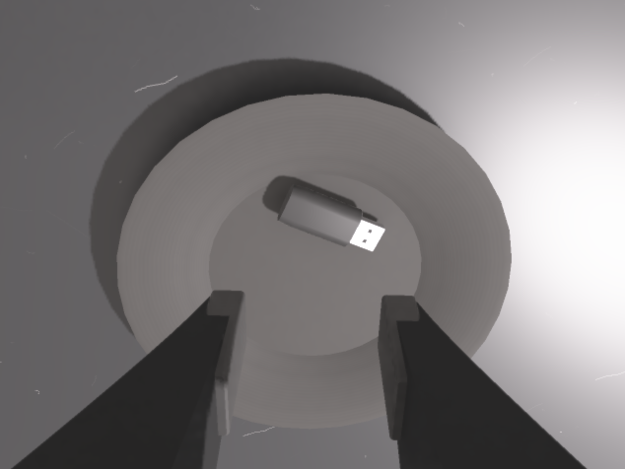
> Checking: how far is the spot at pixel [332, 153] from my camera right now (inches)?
About 9.3 in
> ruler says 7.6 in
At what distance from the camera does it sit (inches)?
7.6 in
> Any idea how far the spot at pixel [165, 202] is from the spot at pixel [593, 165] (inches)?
About 5.9 in
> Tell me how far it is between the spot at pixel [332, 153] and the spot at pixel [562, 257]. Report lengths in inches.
About 4 in
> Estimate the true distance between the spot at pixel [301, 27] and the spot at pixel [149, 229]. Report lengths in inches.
About 3.3 in
